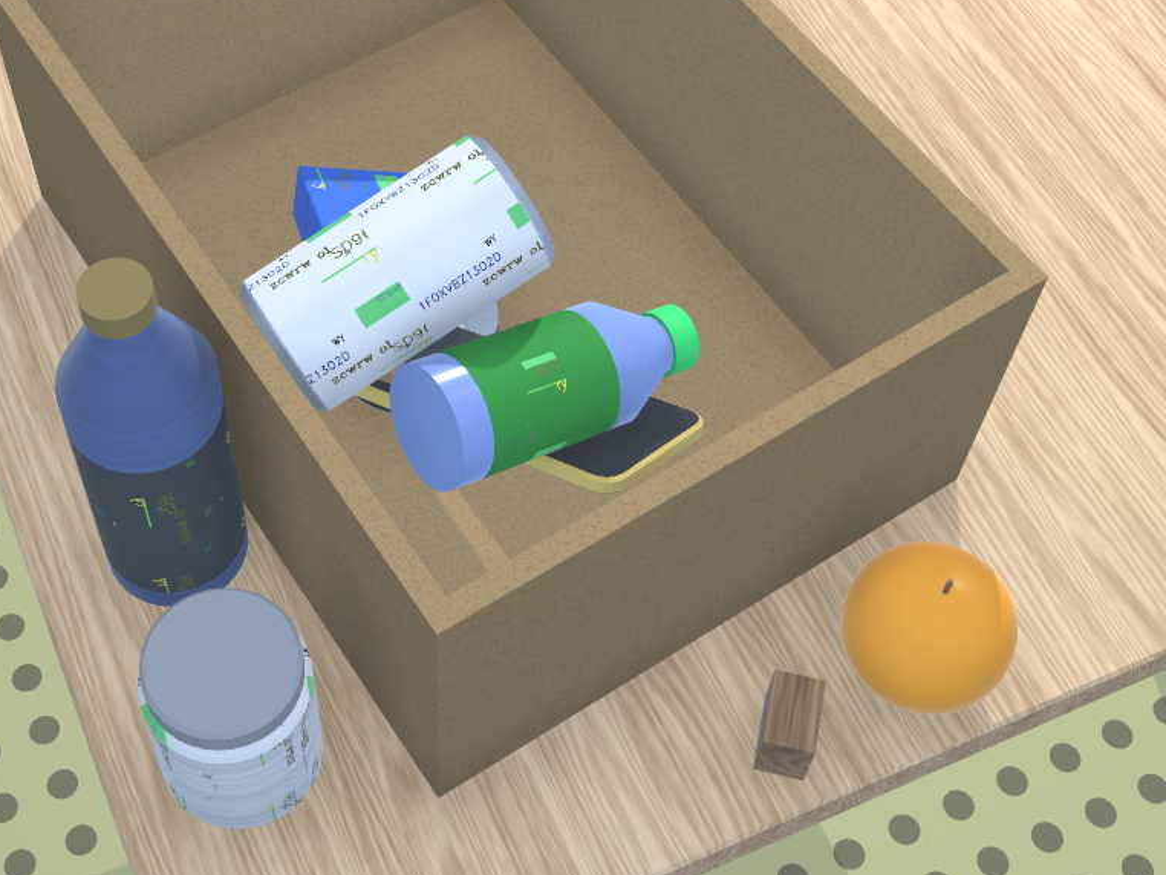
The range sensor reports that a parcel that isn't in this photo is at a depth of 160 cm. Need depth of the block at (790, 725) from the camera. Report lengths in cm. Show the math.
True size ≈ 2.5 cm
Edge pixels: (761, 720), (818, 729)
Size in pixels = √((818 − 761)² + (729 − 720)²) = 58 px
Focal length ≈ 1900 px
Distance = focal length × true size / size in pixels = 1900 × 2.5 / 58 = 81.9 cm
